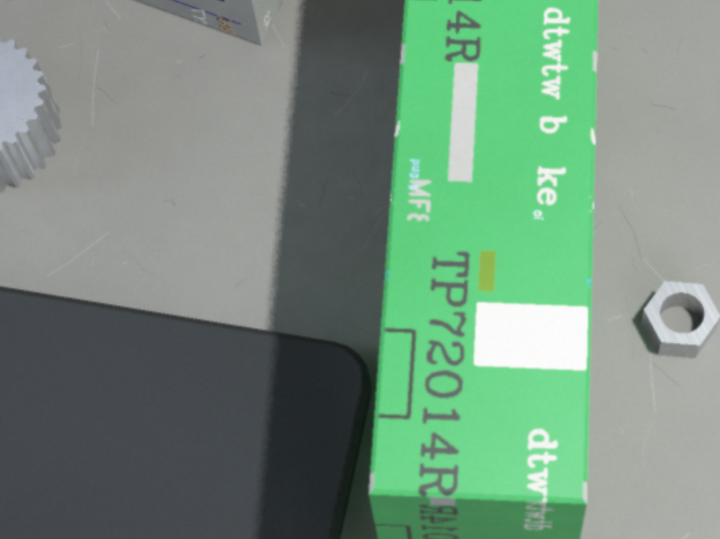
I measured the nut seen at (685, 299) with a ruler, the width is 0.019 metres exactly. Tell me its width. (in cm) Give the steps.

Actual span ≈ 1.9 cm (your figure)
There's nothing to calculate: the width is 1.9 cm.
